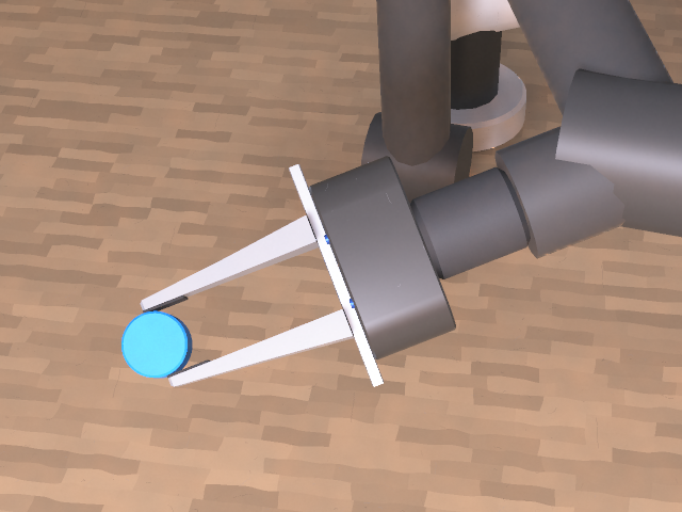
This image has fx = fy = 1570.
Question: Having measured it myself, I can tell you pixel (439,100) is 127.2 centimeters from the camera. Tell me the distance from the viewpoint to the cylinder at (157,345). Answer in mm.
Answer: Approximately 778 millimeters.

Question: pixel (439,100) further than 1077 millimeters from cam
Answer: Yes.

